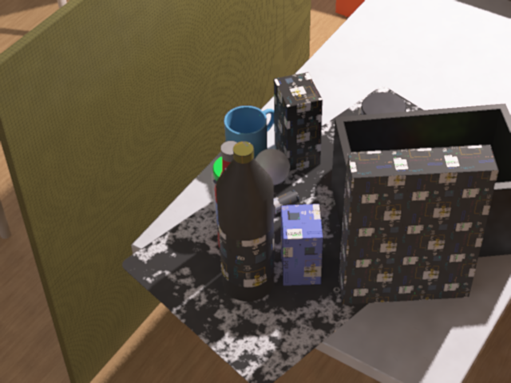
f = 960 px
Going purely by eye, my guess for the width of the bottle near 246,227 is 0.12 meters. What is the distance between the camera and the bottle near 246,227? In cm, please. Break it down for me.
Physical size ≈ 8.5 cm
Opposite edges: (218, 221), (273, 221)
Size in pixels = 273 - 218 = 55 px
Depth = focal length * physical size / size in pixels = 960 * 8.5 / 55 = 148.4 cm
